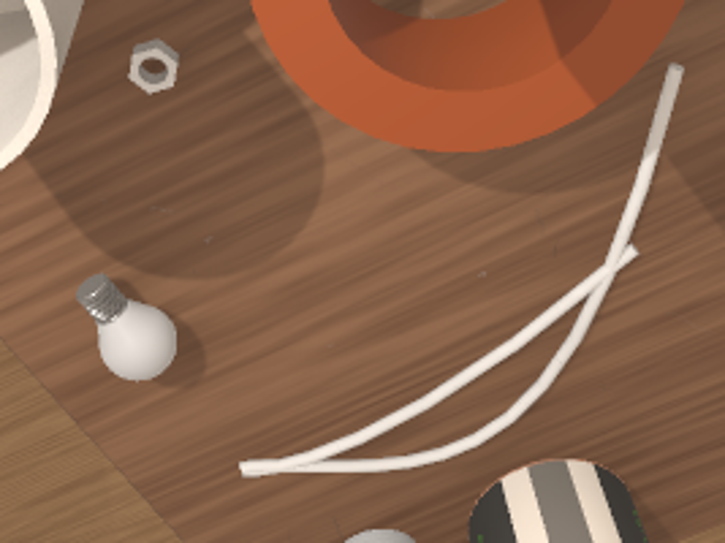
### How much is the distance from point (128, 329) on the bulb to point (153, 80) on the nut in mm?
In the real scene, point (128, 329) on the bulb and point (153, 80) on the nut are separated by 82 millimetres, point to point.

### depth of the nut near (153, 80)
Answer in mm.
The nut near (153, 80) is at a depth of 325 millimetres.

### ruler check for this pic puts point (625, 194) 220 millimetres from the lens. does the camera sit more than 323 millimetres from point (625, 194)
No.

